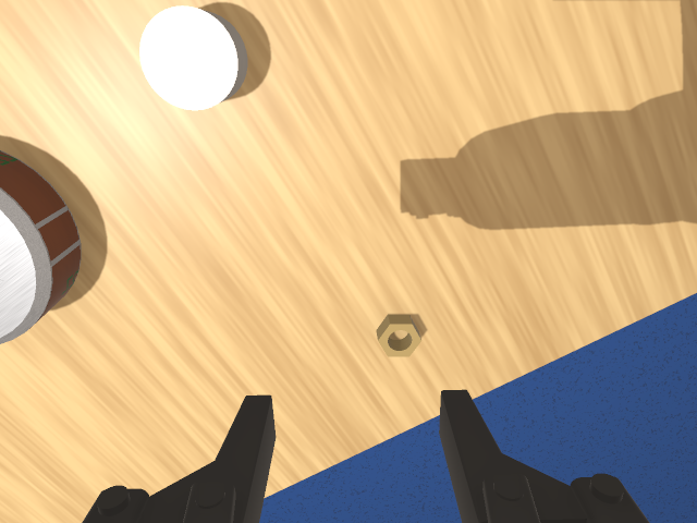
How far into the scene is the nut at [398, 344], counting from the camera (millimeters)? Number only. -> 255
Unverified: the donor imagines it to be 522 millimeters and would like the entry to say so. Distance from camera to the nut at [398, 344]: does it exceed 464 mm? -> No
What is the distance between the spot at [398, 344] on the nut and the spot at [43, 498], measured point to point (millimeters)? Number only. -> 234
